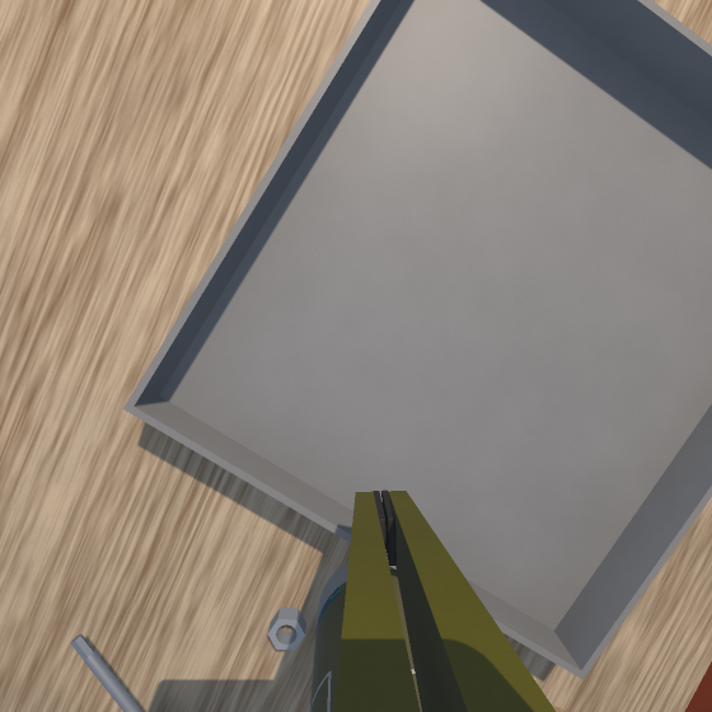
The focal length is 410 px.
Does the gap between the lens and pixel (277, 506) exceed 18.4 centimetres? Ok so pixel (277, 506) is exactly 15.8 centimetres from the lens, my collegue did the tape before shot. No
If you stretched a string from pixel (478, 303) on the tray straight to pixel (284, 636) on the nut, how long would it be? Roughly 14.8 centimetres
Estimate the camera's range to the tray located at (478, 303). Roughly 15.2 centimetres
